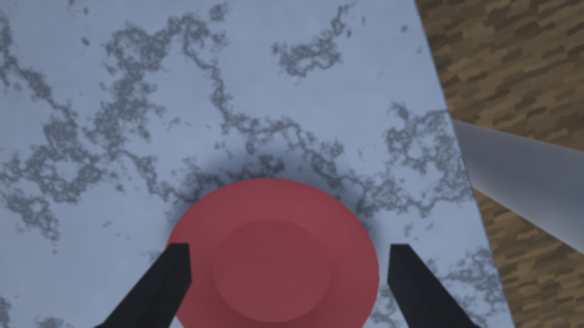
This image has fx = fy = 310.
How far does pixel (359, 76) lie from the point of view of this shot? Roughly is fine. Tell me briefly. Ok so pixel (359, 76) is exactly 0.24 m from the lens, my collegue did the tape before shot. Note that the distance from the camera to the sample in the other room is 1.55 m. Using the given value, 0.24 m.
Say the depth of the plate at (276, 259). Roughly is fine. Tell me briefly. That's 0.28 m.
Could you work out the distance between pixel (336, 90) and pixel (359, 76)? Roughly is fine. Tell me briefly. Straight line: 0.02 m.
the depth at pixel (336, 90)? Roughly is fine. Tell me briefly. 0.24 m.
